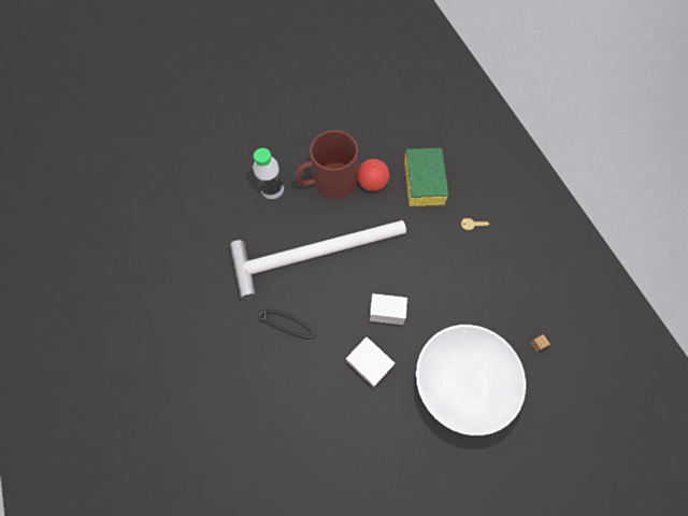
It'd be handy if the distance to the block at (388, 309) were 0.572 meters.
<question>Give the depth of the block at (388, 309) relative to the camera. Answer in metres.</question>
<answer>0.791</answer>
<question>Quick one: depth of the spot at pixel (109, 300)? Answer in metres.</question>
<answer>0.853</answer>
